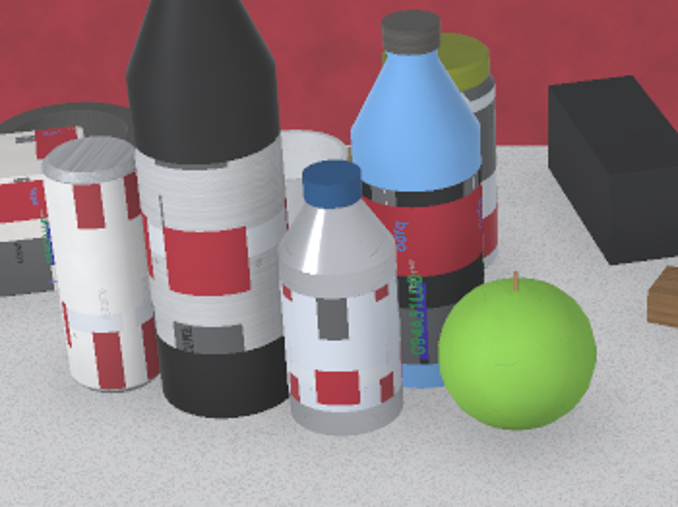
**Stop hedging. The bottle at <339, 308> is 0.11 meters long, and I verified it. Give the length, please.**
0.11 meters

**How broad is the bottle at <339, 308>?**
0.045 meters

